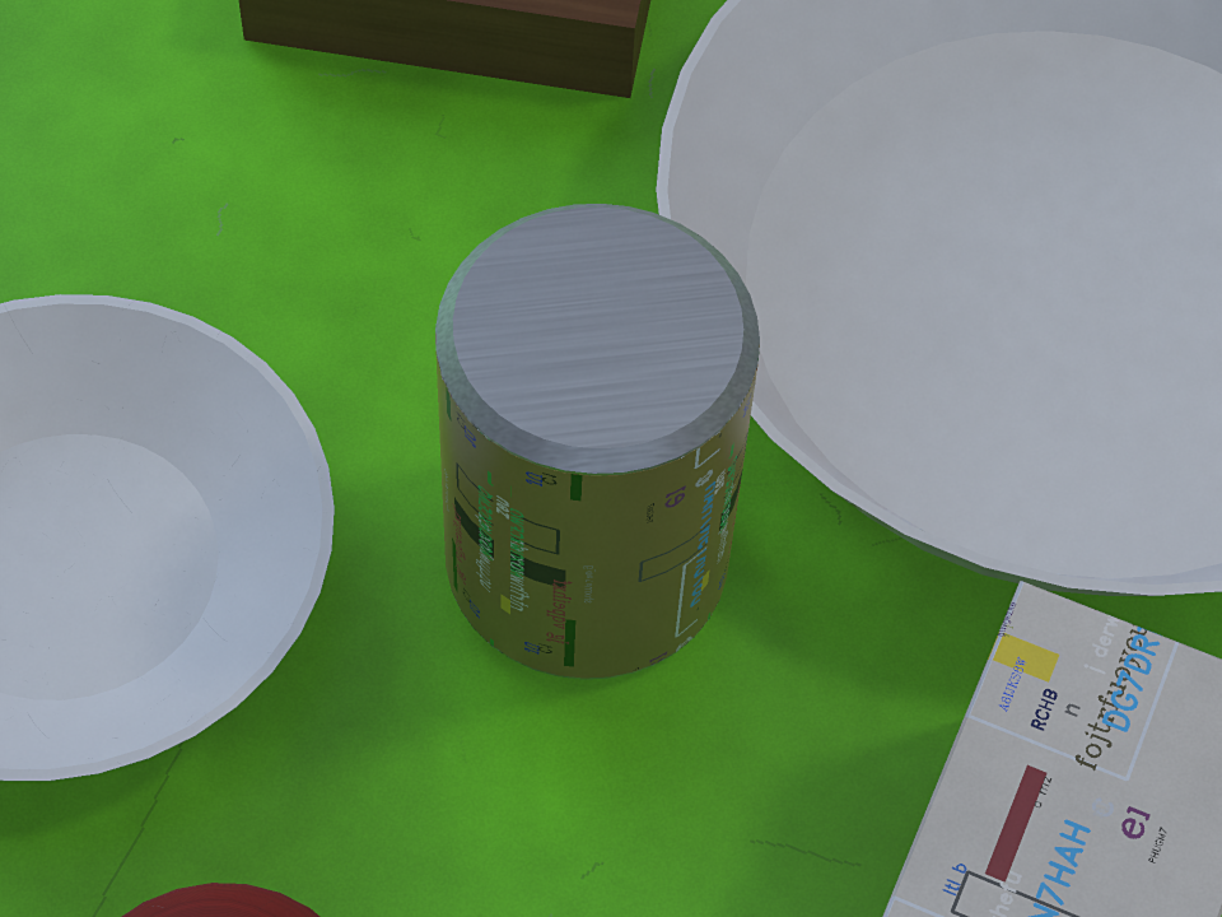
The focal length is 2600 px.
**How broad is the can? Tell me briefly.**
Probably around 2.8 inches.

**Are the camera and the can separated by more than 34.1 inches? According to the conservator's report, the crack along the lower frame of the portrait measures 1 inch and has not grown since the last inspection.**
No.

